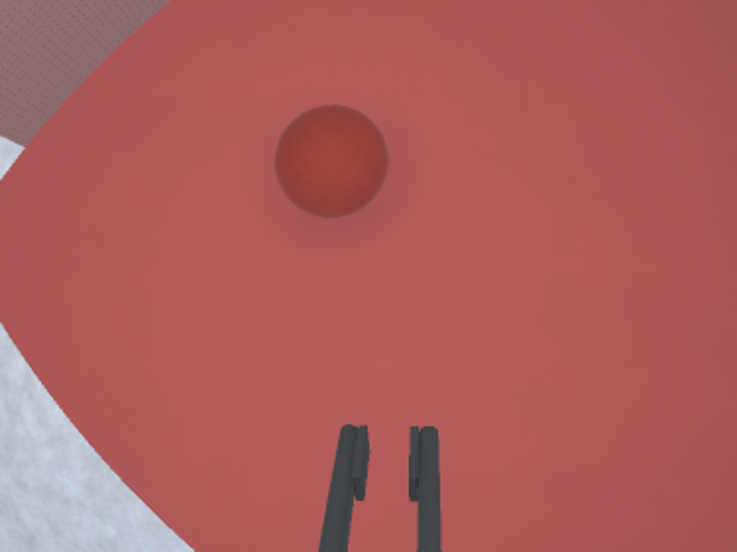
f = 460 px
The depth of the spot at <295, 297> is 30.7 cm.
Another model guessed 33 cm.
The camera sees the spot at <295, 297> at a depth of 30.7 cm.
